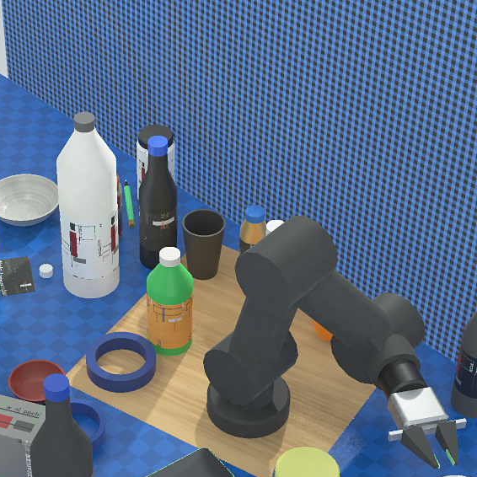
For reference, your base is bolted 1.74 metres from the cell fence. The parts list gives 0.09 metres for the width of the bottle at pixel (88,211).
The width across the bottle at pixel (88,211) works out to 0.09 metres.
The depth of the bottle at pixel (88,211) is 2.21 metres.
